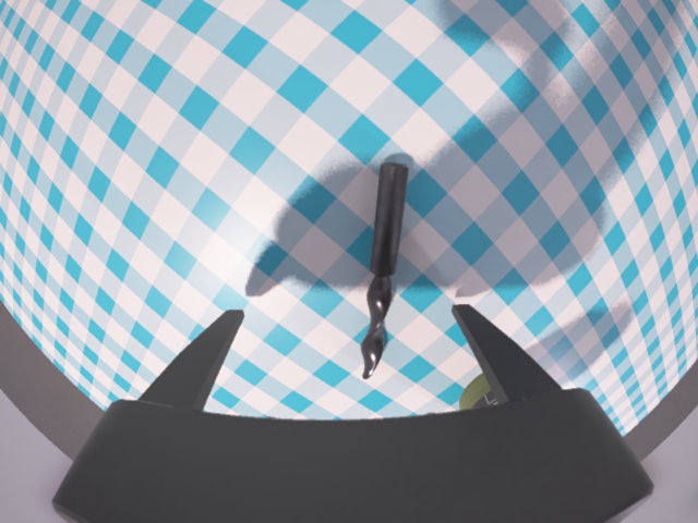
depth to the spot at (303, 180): 12 cm
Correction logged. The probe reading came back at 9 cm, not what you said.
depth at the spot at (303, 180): 9 cm
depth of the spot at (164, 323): 11 cm
